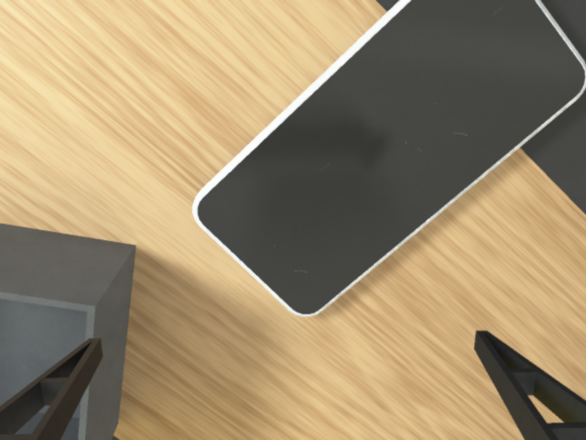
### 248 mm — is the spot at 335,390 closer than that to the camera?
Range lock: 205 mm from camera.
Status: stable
yes

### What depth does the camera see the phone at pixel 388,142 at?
168 mm

